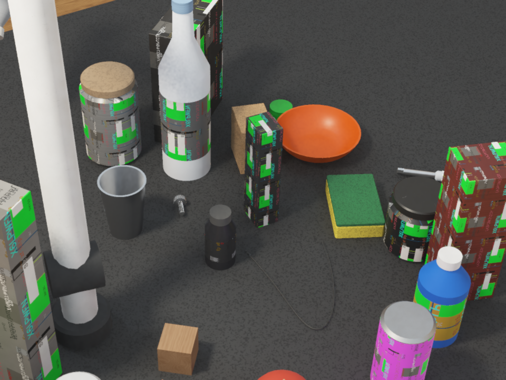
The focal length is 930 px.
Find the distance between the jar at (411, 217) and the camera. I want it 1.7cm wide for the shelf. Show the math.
Actual size ≈ 6.7 cm
Edges: (387, 212), (433, 222)
Size in the image = √((433 - 387)² + (222 - 212)²) = 47 px
Depth = focal length · actual size / size in the image = 930 · 6.7 / 47 = 132.6 cm
